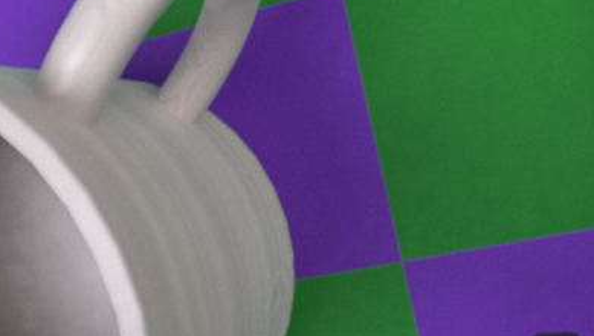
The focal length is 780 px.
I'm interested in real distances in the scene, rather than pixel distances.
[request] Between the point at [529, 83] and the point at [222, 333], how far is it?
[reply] About 0.082 m.
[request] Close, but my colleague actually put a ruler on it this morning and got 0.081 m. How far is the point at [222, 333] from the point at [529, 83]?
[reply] 0.081 m.
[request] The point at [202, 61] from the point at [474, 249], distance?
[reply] About 0.067 m.
